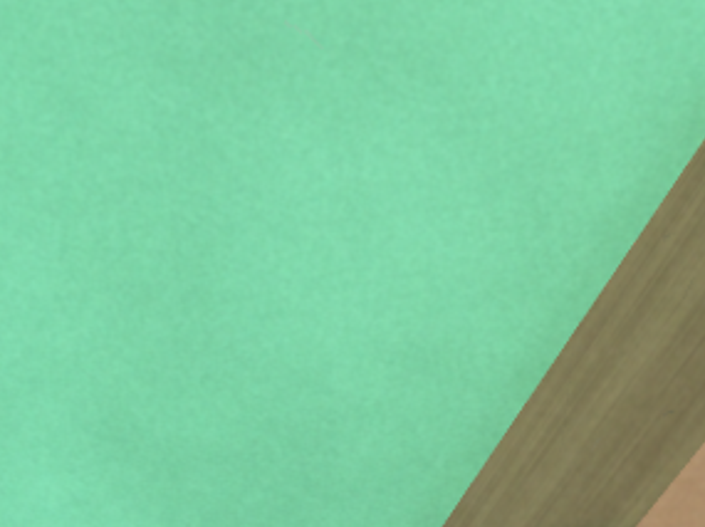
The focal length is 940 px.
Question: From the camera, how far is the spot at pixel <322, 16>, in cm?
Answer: 9.4

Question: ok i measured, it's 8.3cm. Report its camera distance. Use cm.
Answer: 8.3

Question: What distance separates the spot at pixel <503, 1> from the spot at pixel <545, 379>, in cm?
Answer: 3.8

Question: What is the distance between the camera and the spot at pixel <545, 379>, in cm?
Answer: 9.6

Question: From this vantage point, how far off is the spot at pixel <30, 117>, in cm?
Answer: 9

